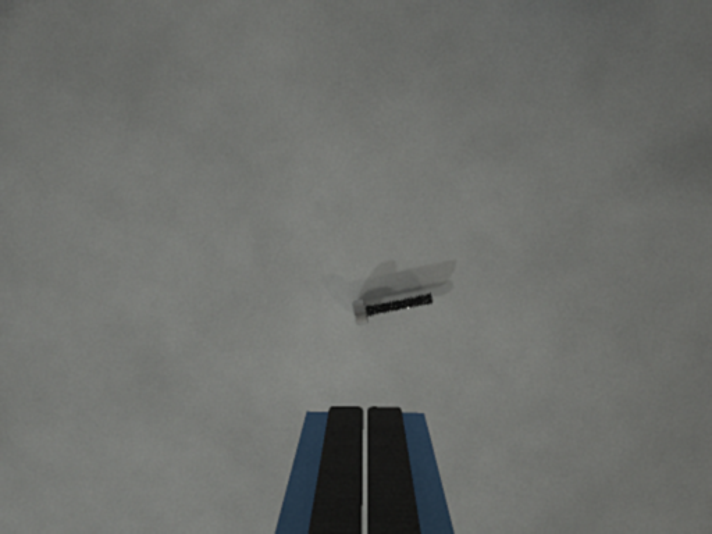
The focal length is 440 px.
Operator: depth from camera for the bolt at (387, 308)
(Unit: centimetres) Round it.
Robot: Approx. 20 centimetres
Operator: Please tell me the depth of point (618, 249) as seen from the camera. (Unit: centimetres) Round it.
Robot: Approx. 20 centimetres
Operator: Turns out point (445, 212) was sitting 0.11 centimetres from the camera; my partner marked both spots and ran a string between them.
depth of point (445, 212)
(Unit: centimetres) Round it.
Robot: Roughly 20 centimetres. The 0.11 centimetres figure must have the wrong number or unit.
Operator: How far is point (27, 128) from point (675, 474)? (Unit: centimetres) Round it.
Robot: Approx. 34 centimetres
